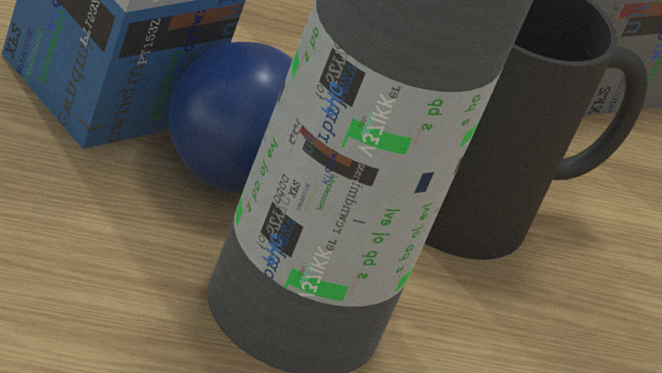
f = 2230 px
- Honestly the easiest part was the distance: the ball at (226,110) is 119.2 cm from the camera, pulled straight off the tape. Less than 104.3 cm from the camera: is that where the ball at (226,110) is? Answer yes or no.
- no
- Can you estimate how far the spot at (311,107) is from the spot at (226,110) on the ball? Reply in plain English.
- The 3D distance between the spot at (226,110) on the ball and the spot at (311,107) comes to 13.4 cm.
